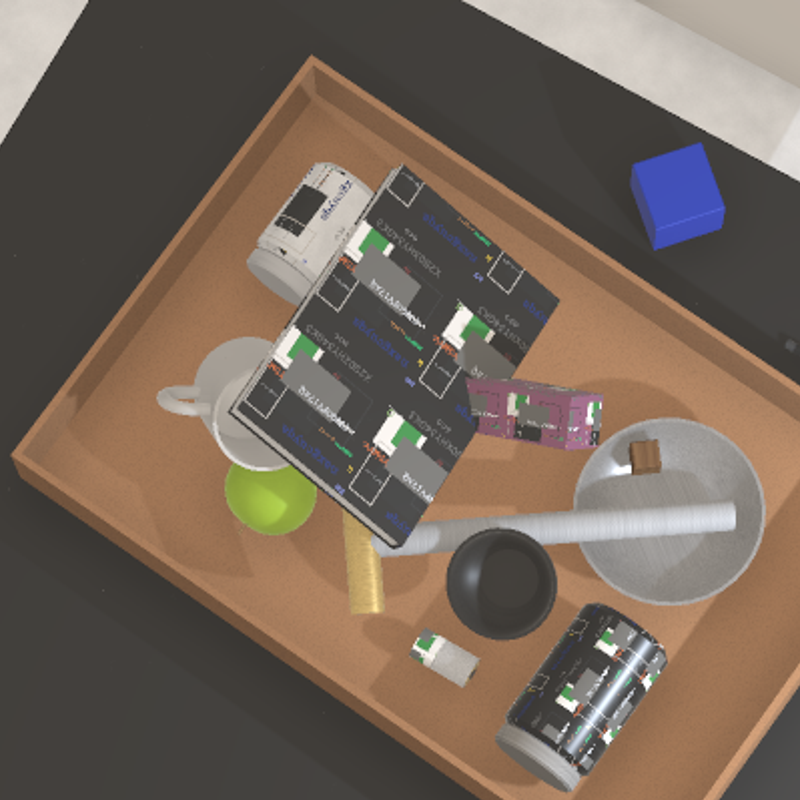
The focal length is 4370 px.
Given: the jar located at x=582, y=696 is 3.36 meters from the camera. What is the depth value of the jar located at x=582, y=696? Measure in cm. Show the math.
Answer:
Distance from the camera = 336.0 cm (as stated)
No estimate is needed, so the answer is 336.0 cm.
